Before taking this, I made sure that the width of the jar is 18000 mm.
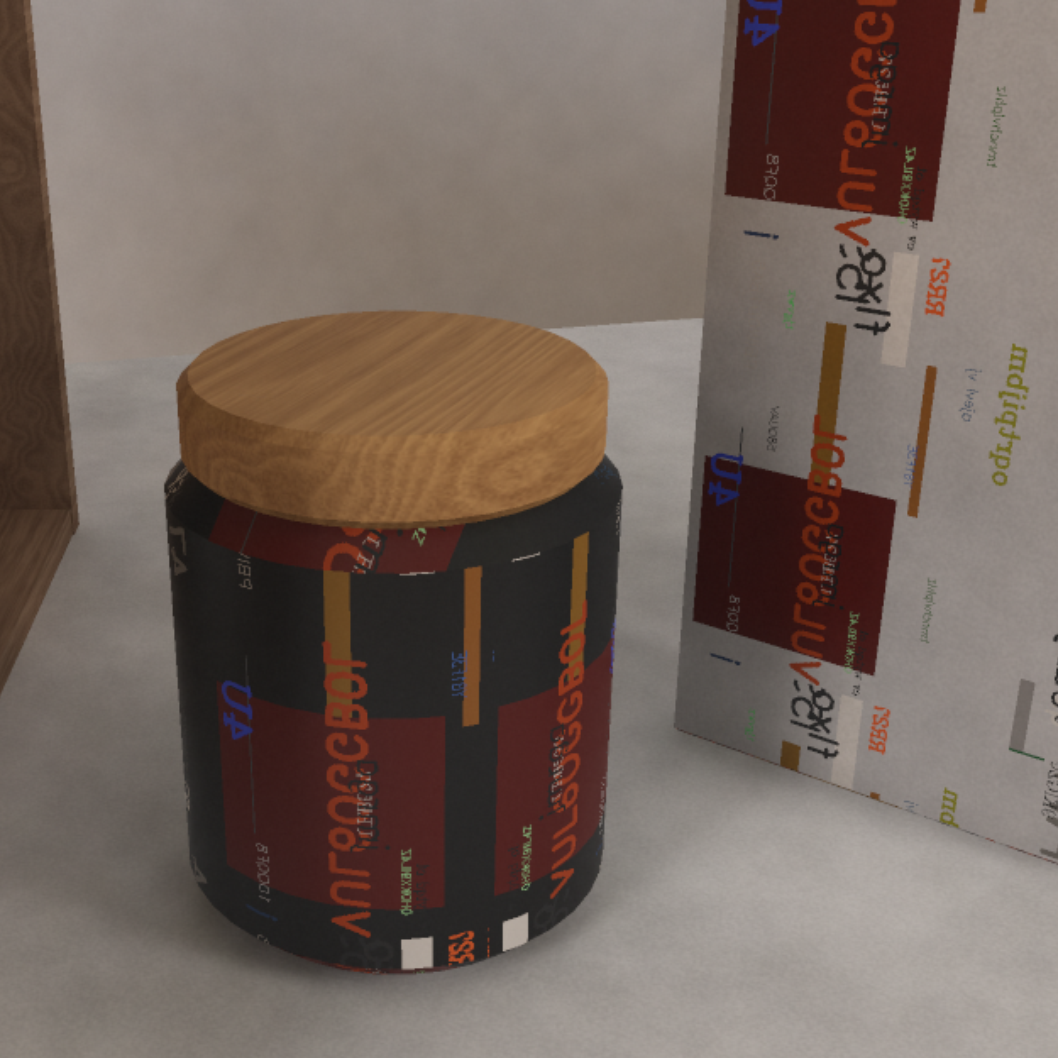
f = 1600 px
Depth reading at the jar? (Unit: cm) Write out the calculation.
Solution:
18000 mm can't be right, so I'll go by the picture.
True size ≈ 7.3 cm
Edge pixels: (175, 643), (613, 643)
Apparent size = 613 − 175 = 438 px
Distance = focal length × true size / apparent size = 1600 × 7.3 / 438 = 26.7 cm
